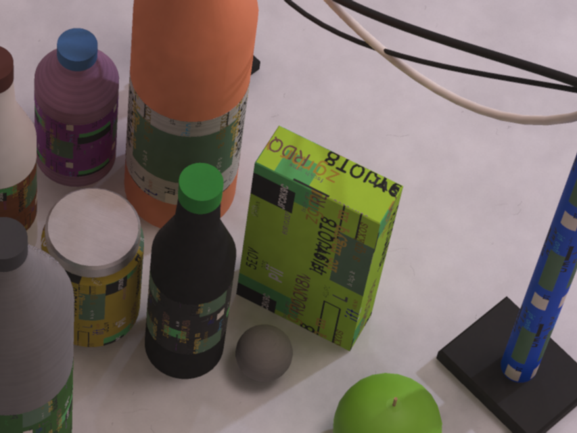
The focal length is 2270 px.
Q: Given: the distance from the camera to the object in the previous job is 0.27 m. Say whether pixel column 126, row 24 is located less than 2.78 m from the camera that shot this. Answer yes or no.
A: Yes
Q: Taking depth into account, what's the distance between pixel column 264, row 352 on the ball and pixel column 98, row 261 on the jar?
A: ~0.15 m
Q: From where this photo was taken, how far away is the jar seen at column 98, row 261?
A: ~1.61 m
